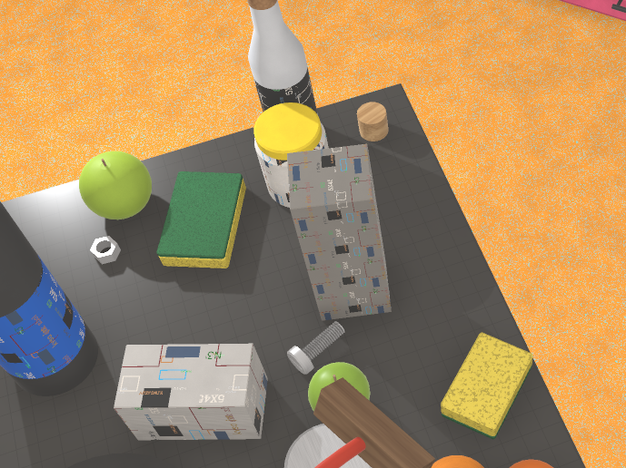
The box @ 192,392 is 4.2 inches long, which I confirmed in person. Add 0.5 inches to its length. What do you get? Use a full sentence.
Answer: Going by the figure you gave, it's 4.7 inches.
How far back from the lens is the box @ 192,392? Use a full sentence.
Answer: The camera sees the box @ 192,392 at a depth of 27.7 inches.
